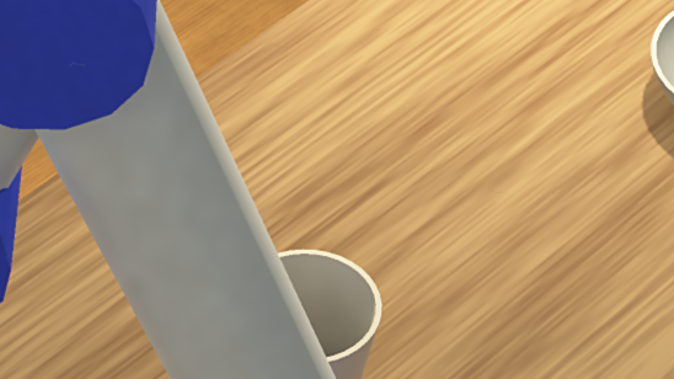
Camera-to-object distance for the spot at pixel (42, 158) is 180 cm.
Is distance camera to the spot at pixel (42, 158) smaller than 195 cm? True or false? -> true
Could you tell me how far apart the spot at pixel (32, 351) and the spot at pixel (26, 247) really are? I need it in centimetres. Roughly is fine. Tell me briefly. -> Straight line: 6 cm.
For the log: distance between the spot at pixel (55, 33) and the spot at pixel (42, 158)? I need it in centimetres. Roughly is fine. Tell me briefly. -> Straight line: 121 cm.
